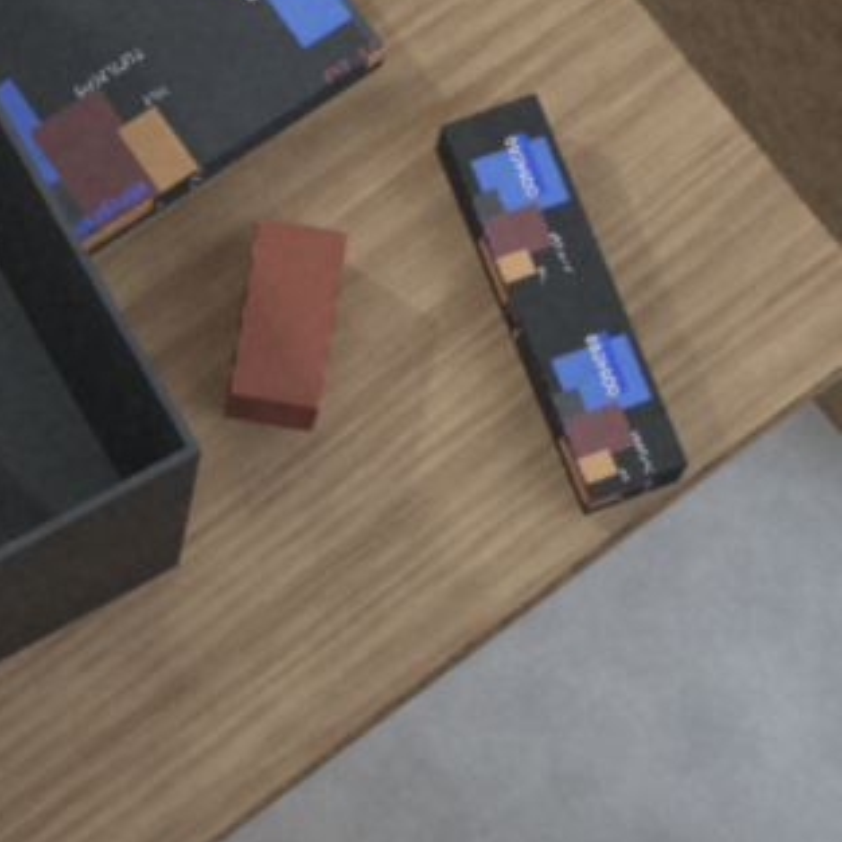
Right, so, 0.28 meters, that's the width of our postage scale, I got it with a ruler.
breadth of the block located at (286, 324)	0.04 meters
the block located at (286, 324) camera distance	2.39 meters
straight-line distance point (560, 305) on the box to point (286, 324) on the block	0.13 meters
